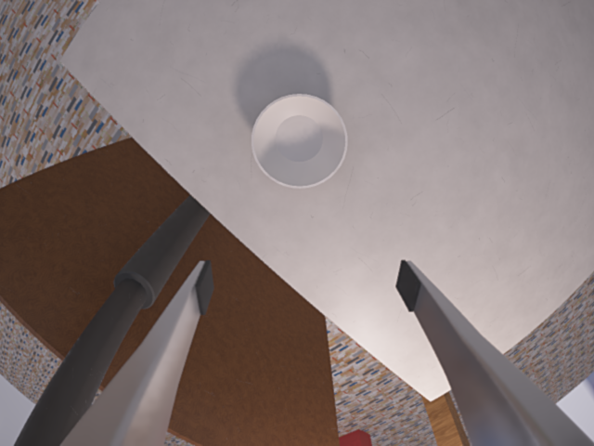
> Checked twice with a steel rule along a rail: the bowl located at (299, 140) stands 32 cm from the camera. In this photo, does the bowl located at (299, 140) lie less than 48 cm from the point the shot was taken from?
yes
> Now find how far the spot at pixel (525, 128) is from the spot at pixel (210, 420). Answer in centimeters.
65
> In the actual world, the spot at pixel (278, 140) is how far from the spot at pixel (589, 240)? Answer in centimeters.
59
